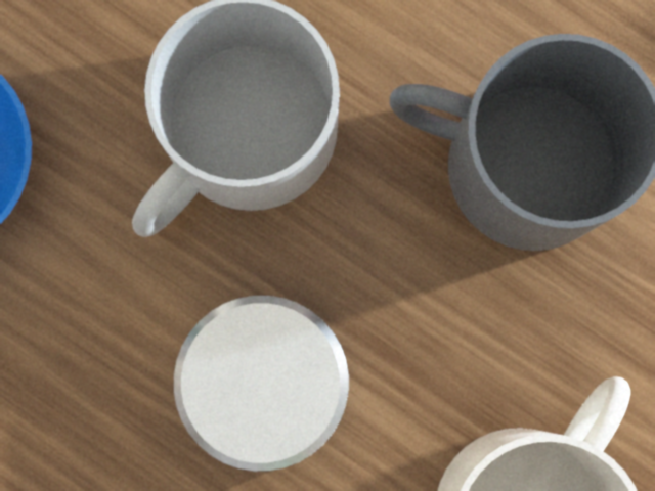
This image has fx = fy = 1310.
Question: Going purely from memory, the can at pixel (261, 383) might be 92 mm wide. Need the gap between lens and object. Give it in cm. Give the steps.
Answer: Physical span ≈ 8.4 cm
Edge pixels: (174, 383), (347, 383)
Span in pixels = 347 − 174 = 173 px
Distance from the camera = focal length × physical span / span in pixels = 1310 × 8.4 / 173 = 63.6 cm
